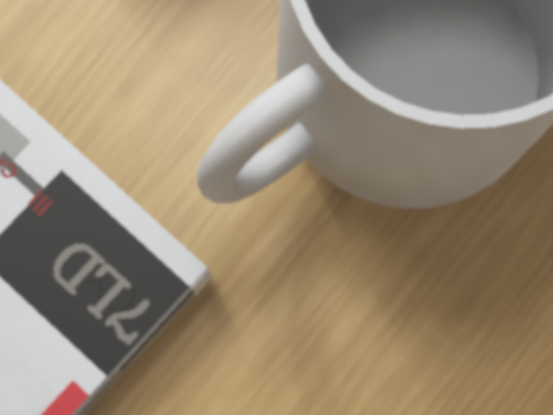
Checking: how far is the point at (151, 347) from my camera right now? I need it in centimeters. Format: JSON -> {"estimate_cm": 38.5}
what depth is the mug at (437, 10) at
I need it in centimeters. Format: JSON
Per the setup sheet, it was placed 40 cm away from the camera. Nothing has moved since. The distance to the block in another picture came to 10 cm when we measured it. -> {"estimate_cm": 40}
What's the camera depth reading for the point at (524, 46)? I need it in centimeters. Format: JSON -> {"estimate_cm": 39.8}
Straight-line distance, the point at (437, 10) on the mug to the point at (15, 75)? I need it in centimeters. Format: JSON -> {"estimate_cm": 13.3}
